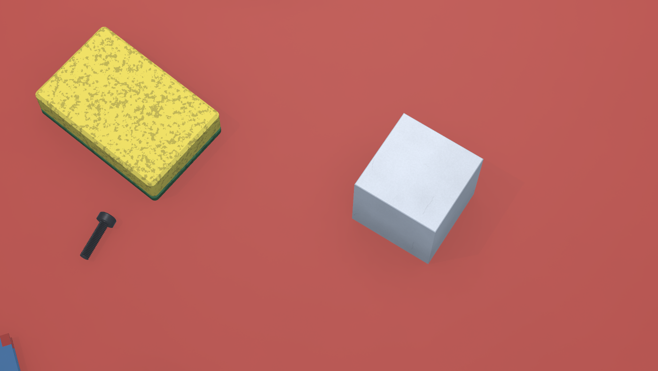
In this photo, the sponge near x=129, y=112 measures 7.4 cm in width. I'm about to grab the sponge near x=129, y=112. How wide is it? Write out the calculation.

Actual span ≈ 7.4 cm (from the question)
No estimate is needed, so the answer is 7.4 cm.
